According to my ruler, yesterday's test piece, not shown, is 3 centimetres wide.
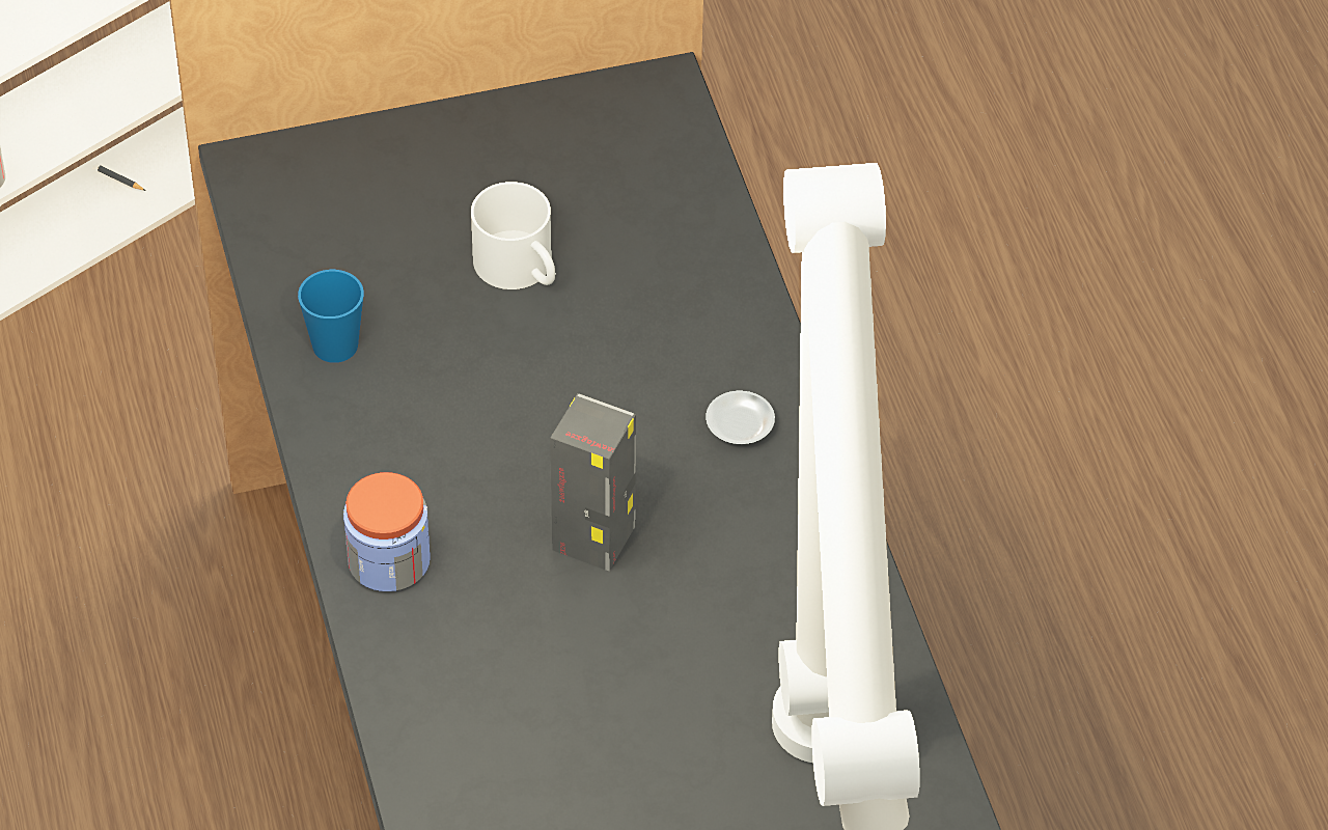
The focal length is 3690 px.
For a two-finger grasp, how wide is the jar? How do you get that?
Depth: about 392.1 cm
Endpoints: (346, 534), (427, 528)
Span in the image = sqrt((427 - 346)^2 + (534 - 528)^2) = 81 px
Actual span = depth * span in the image / focal length = 392.1 * 81 / 3690 = 8.6 cm
